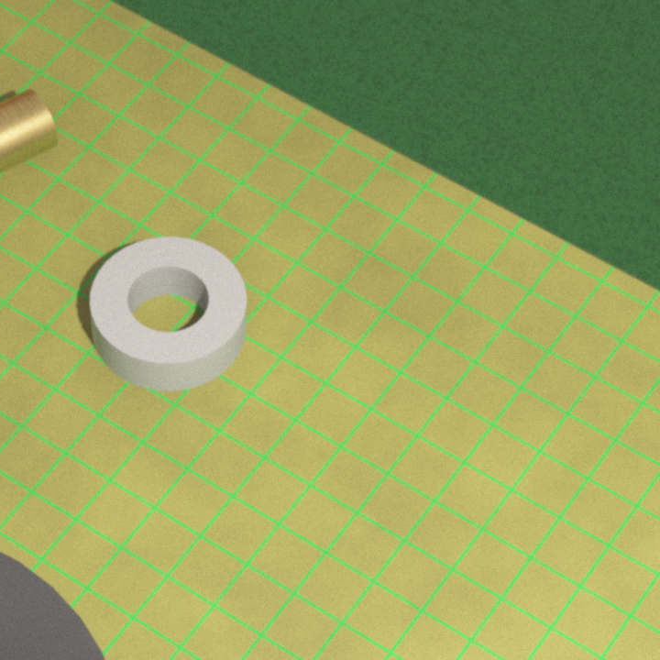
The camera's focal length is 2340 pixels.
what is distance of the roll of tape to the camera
Estimated at 90.2 centimetres.
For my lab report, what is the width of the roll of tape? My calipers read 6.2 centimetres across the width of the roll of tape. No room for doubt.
It's 6.2 centimetres, as stated.
